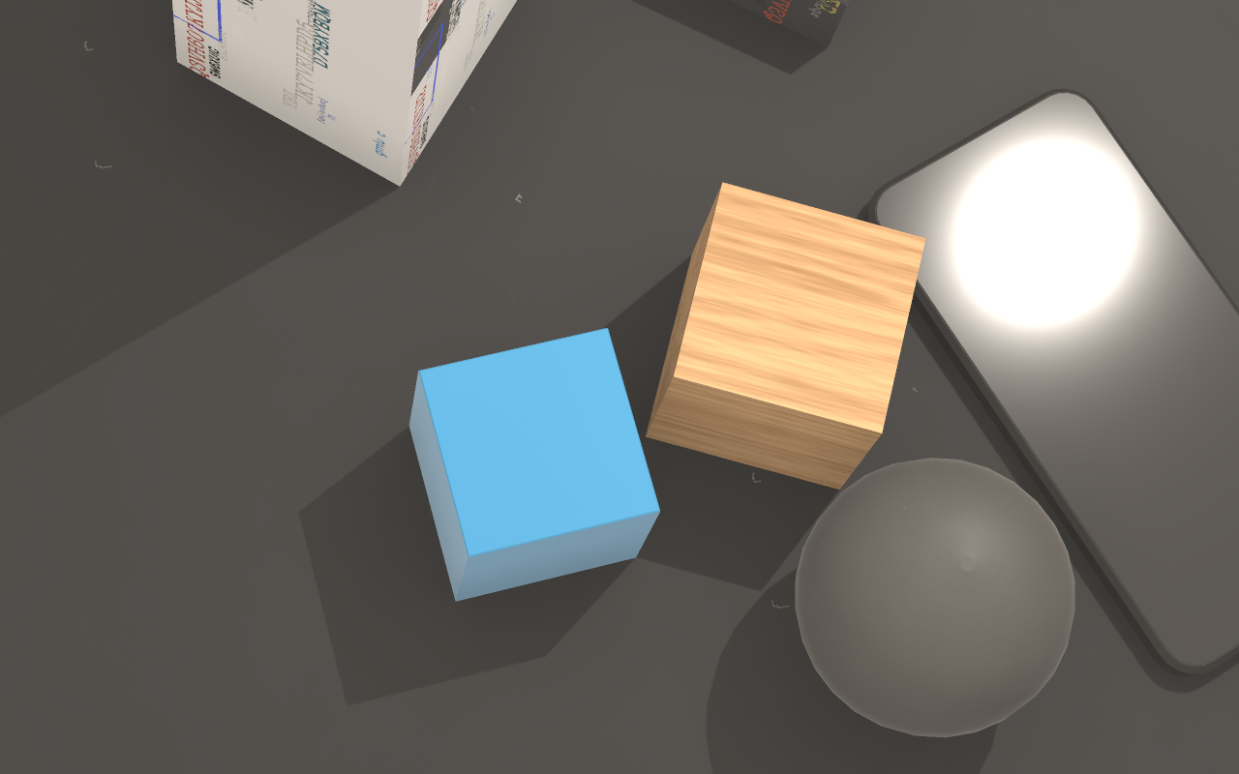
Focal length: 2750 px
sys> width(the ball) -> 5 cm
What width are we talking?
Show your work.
Actual span ≈ 5.0 cm (from the question)
So the width is 5.0 cm.
